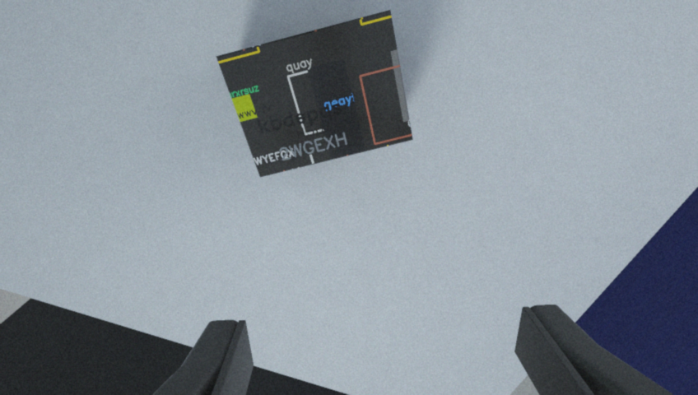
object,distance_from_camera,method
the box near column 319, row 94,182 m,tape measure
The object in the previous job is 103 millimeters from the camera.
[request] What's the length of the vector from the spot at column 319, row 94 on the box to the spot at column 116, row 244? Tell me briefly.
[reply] I get 198 millimeters.
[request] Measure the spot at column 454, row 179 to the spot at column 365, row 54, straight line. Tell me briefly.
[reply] It comes to 119 millimeters.
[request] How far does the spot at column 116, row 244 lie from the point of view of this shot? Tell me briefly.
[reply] It's about 266 millimeters away.
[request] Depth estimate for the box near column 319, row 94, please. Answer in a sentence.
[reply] I think there's been a mix-up: it looks like 182 millimeters, not 182 m.
